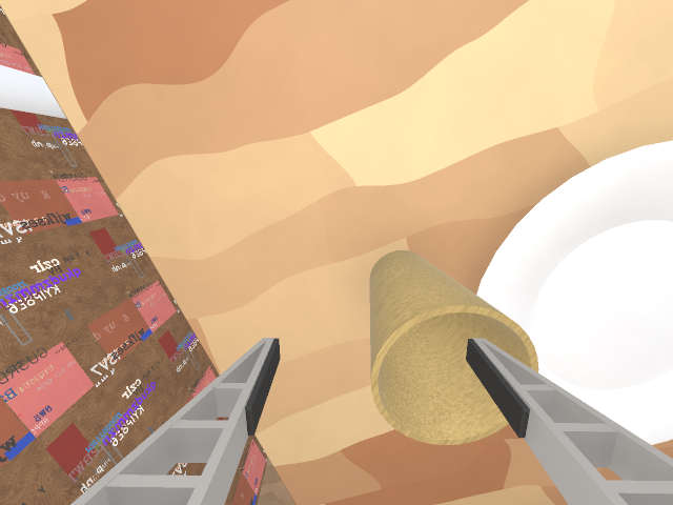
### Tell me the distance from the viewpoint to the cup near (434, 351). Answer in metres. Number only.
0.185

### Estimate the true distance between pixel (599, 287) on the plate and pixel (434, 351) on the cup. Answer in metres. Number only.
0.154

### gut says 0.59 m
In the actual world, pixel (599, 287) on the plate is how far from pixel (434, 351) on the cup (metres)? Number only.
0.154

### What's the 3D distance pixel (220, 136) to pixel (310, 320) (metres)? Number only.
0.154

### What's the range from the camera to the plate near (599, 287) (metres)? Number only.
0.231

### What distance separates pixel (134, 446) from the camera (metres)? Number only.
0.35

